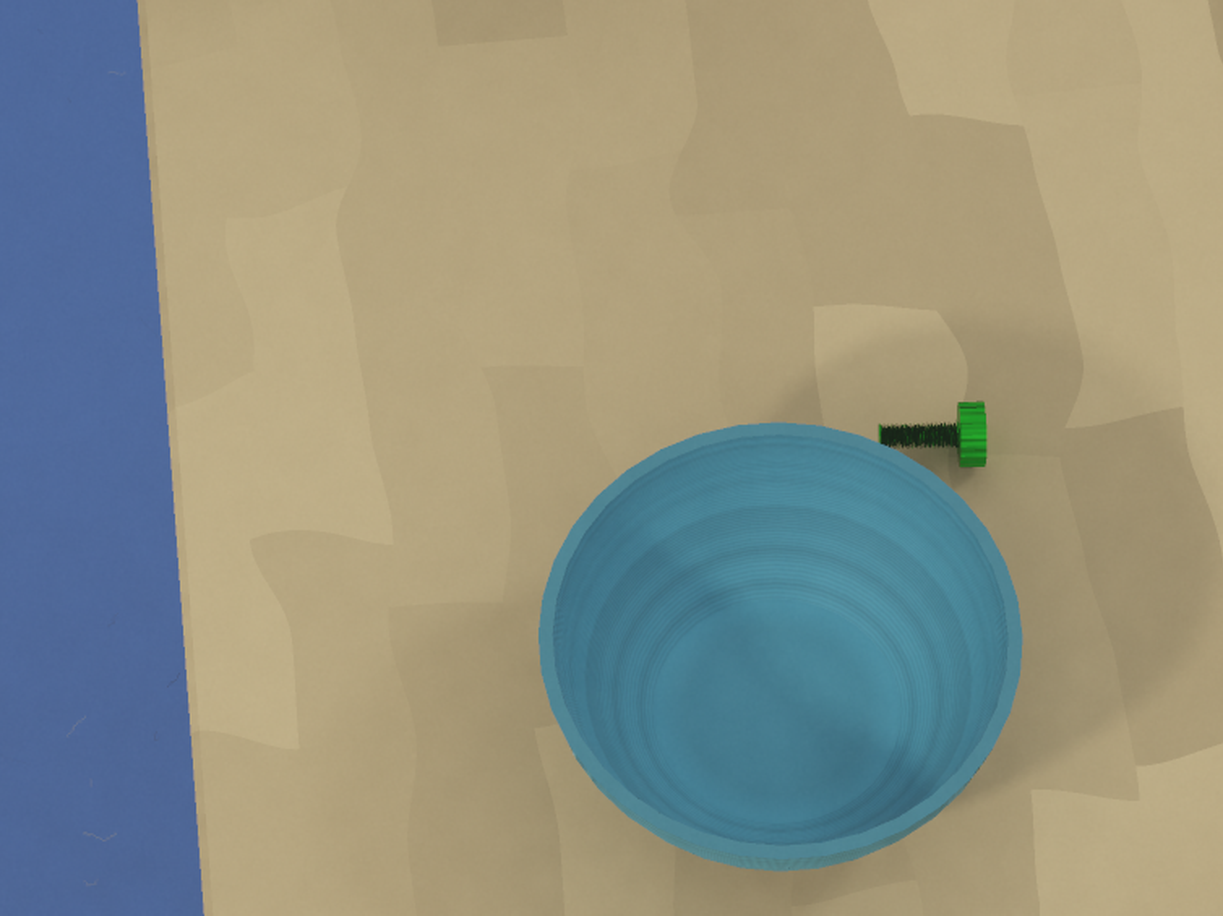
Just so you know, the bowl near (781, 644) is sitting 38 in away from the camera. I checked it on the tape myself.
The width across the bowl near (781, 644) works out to 3.5 in.
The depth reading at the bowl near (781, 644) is 38 in.
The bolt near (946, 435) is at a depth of 38.6 in.
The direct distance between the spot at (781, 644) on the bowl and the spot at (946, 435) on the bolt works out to 2.1 in.
